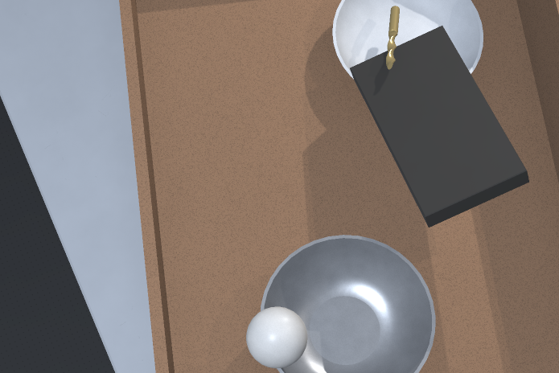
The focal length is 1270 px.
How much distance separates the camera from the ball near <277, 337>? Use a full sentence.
The distance from the camera to the ball near <277, 337> is 1055 millimetres.
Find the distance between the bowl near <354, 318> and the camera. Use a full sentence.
The bowl near <354, 318> sits 1156 millimetres from the camera.
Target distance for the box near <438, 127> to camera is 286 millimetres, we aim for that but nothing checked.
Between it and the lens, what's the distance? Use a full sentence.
Along the camera's viewing axis, the box near <438, 127> is 1135 millimetres out.
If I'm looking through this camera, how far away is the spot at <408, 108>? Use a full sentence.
The scene depth at the spot at <408, 108> is 1155 millimetres.
